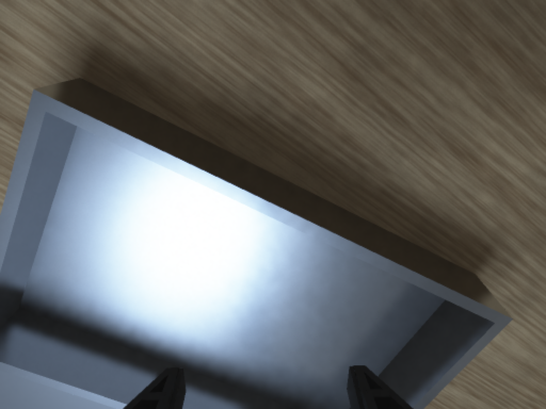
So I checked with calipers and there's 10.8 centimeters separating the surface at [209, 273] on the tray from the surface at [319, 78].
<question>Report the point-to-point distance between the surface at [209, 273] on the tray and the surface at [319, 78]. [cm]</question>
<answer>The stated value is 10.8 centimeters.</answer>
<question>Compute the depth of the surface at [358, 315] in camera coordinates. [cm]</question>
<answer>It's 20.8 centimeters away.</answer>
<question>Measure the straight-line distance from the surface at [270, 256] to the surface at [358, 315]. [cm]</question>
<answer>Straight line: 6.1 centimeters.</answer>
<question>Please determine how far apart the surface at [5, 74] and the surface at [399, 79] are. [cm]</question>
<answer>It comes to 16.2 centimeters.</answer>
